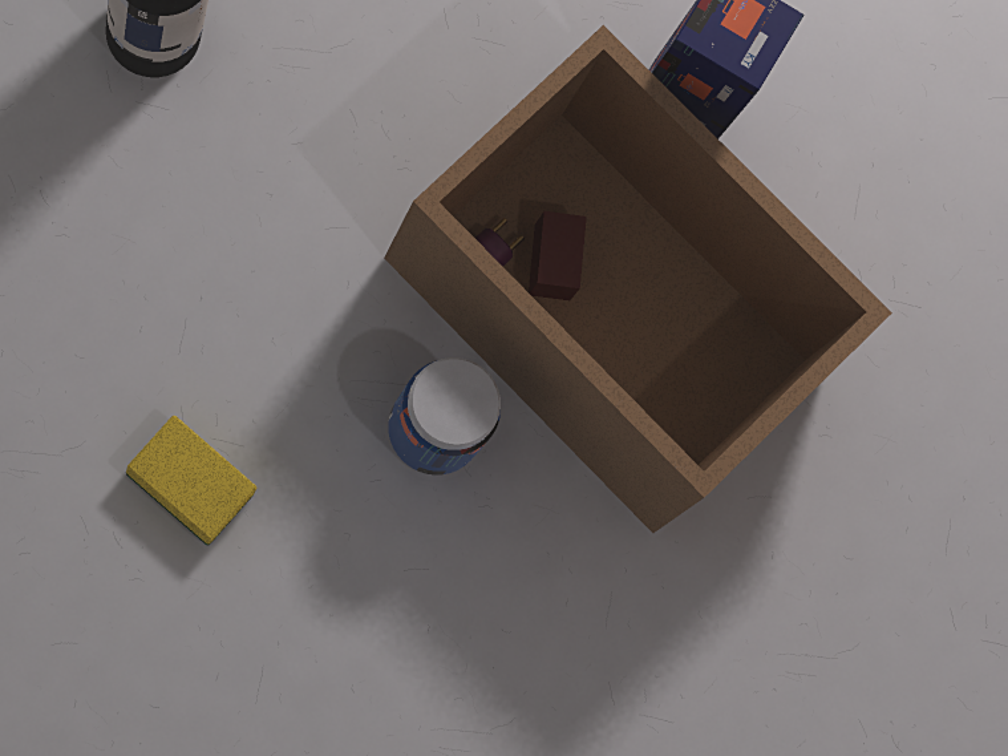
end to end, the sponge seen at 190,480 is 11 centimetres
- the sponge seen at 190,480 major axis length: 11 centimetres.
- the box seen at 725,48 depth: 271 centimetres.
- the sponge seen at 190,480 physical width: 7 centimetres.
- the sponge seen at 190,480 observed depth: 284 centimetres.
